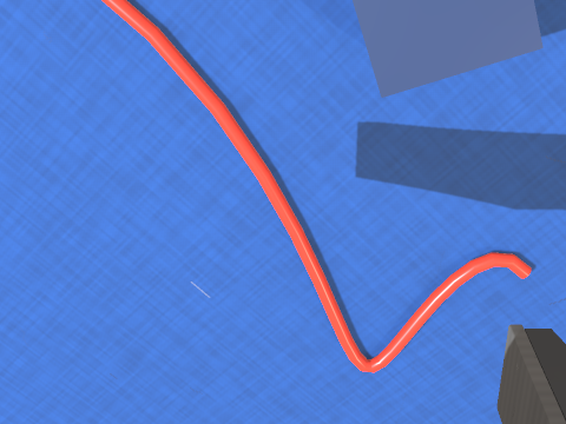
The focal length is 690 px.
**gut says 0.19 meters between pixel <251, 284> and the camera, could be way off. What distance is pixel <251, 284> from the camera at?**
0.243 meters

